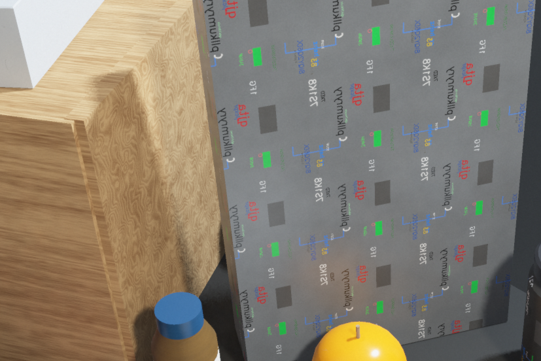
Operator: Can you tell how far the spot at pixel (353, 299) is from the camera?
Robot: Approx. 0.667m.
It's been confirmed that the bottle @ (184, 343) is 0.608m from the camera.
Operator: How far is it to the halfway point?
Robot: 0.304m.
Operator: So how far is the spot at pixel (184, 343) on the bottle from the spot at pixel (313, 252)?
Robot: Approx. 0.103m.
